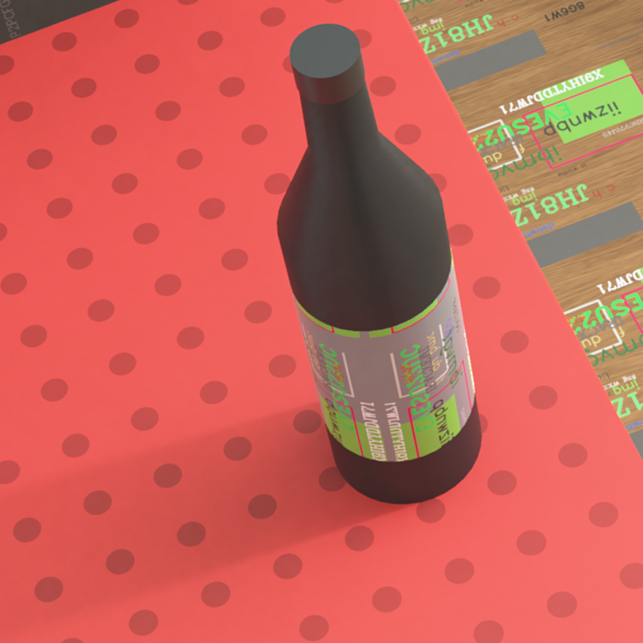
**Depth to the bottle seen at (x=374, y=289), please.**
~127 centimetres.

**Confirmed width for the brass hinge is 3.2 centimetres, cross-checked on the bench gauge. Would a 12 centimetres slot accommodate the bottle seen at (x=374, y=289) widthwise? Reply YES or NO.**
YES.

